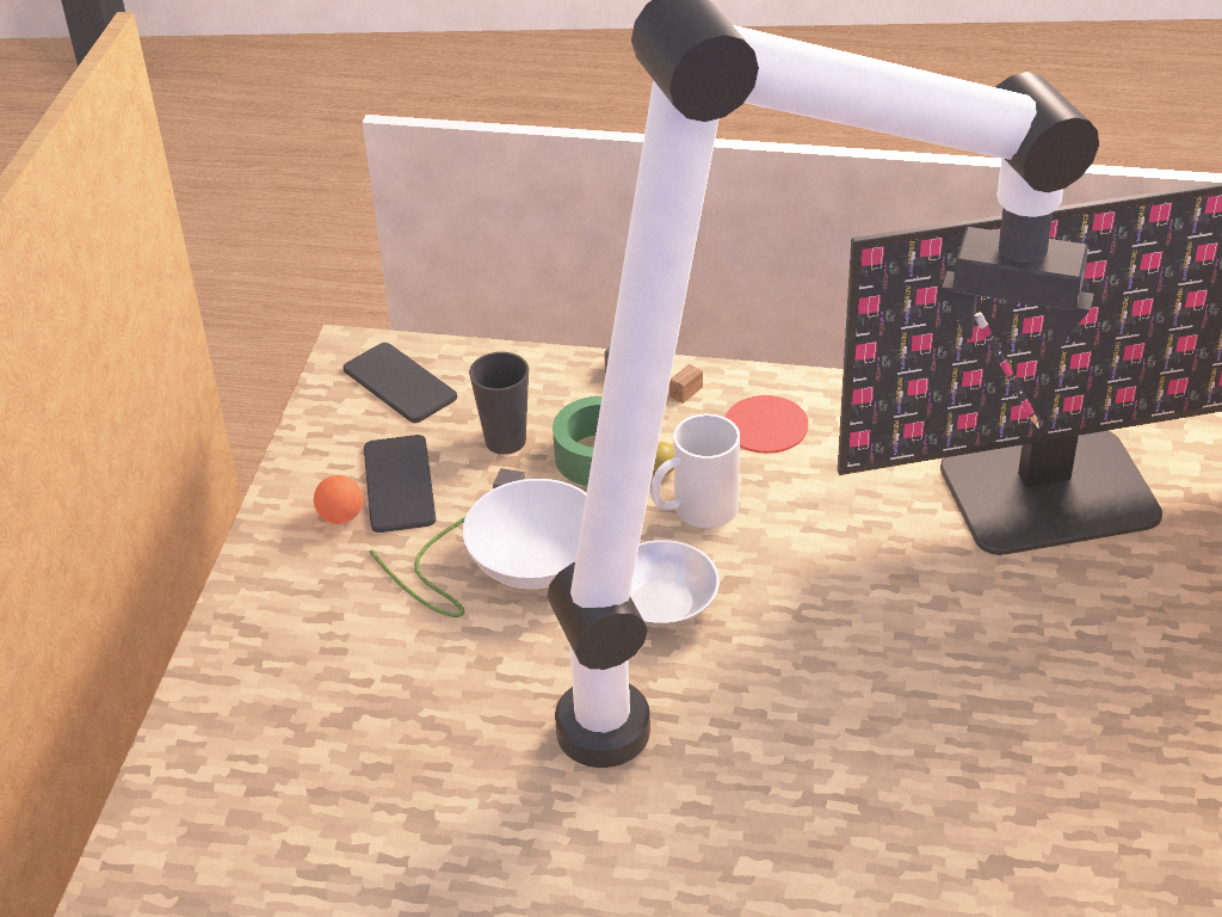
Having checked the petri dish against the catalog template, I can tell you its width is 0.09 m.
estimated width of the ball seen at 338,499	0.05 m
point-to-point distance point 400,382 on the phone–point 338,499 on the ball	0.26 m
